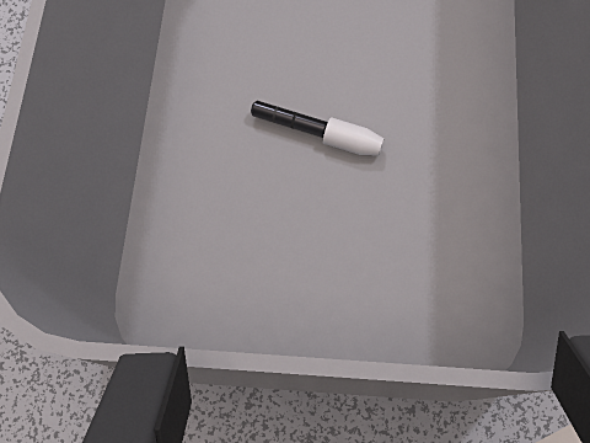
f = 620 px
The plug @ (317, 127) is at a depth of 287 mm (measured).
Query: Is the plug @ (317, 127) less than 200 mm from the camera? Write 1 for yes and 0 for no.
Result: 0
